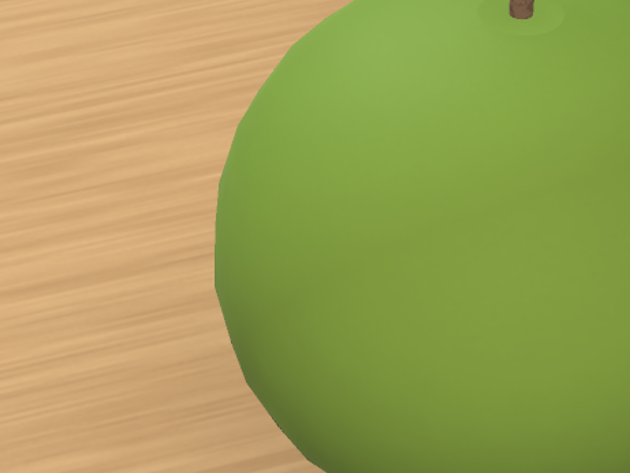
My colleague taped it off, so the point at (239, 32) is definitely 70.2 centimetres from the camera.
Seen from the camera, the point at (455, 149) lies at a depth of 54.4 centimetres.
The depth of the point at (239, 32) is 70.2 centimetres.
